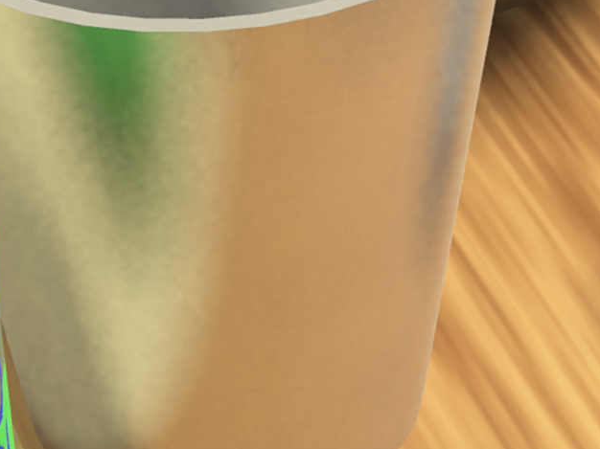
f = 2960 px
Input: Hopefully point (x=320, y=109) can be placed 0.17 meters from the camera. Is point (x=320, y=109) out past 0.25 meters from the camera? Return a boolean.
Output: True
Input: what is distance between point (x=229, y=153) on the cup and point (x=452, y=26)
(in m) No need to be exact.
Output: 0.04 meters
